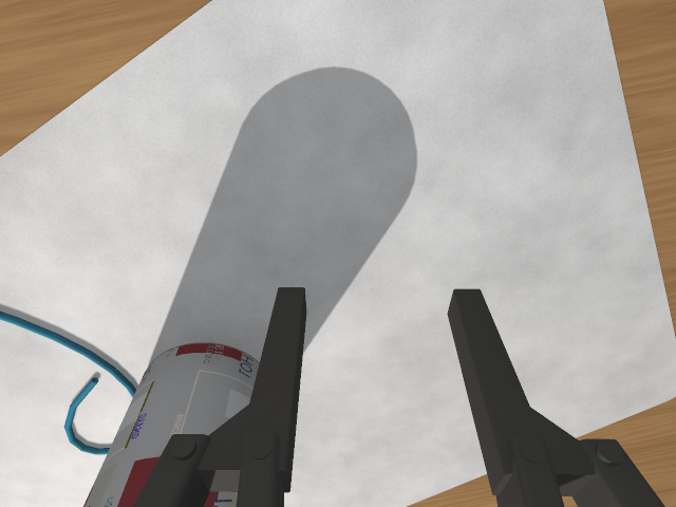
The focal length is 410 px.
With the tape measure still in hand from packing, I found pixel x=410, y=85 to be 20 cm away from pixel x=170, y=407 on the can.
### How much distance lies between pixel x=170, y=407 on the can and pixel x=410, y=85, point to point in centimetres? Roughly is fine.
20

